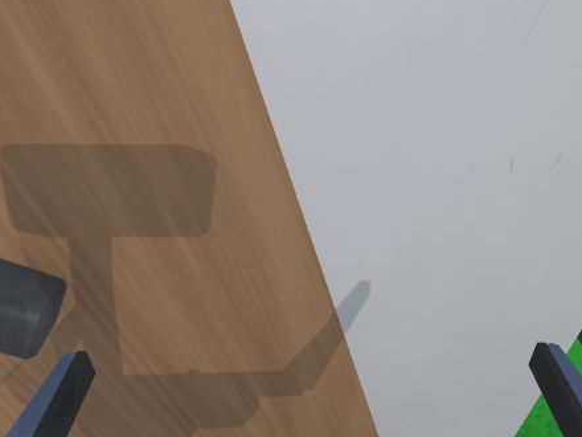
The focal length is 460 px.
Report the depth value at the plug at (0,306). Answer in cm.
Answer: 17
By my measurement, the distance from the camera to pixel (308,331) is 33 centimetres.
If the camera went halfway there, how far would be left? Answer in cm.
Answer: 16.5
